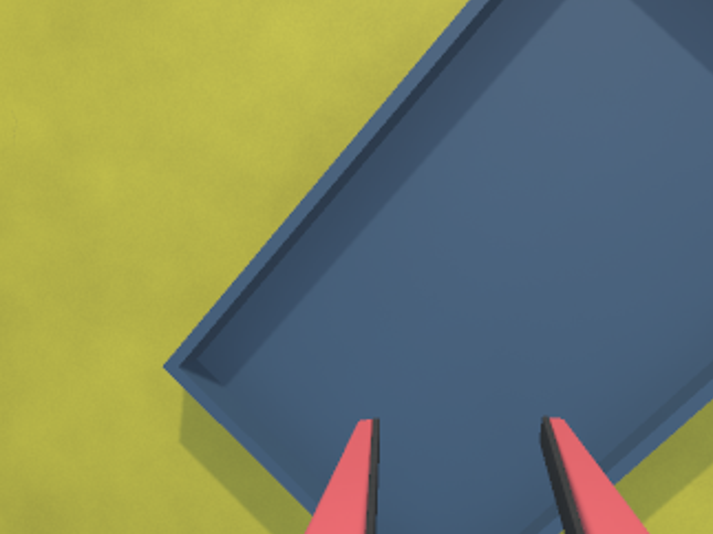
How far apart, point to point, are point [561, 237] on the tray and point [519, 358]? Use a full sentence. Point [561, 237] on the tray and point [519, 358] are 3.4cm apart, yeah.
Taking depth into account, point [561, 237] on the tray and point [519, 358] are 3.4cm apart.

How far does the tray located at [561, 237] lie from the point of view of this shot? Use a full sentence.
The camera sees the tray located at [561, 237] at a depth of 16.5cm.

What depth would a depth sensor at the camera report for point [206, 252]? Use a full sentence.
The distance from the camera to point [206, 252] is 19.6cm.

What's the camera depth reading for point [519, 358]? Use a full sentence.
Seen from the camera, point [519, 358] lies at a depth of 17cm.

